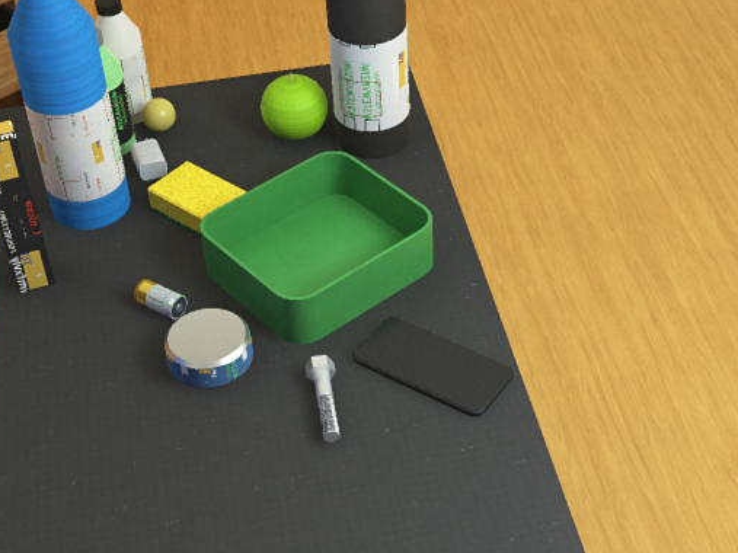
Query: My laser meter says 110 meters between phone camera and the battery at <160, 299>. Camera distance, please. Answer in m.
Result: I think there's been a mix-up: it looks like 1.46 meters, not 110 meters.
